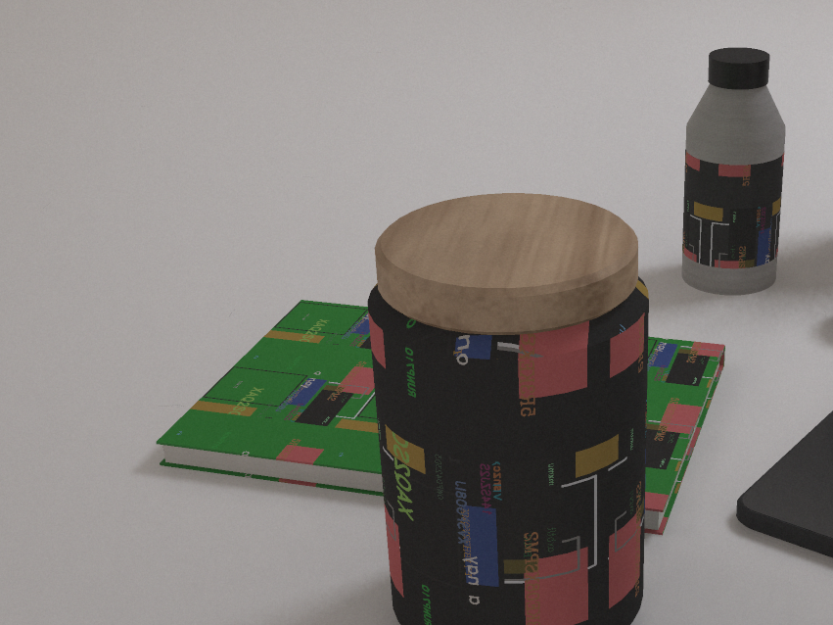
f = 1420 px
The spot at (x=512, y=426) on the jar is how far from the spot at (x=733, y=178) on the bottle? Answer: around 32.4 centimetres
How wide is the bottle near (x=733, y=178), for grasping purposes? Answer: around 4.8 centimetres
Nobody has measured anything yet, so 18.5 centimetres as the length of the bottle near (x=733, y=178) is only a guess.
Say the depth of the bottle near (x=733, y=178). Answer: around 70.8 centimetres
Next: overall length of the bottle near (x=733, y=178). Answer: around 12.4 centimetres
